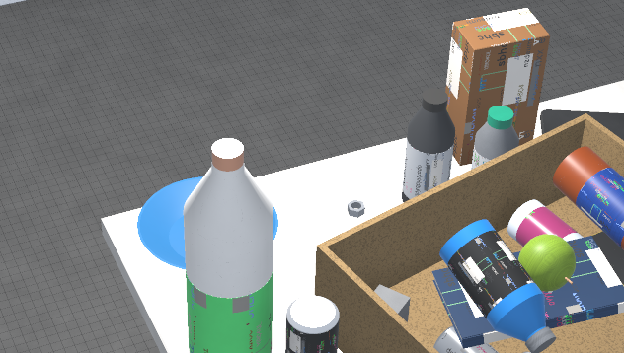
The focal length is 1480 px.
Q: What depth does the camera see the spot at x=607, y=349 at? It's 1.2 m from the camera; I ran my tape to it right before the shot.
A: 1.2 m
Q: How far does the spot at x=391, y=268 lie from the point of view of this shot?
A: approximately 1.2 m
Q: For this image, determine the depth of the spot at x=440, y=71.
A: approximately 2.3 m
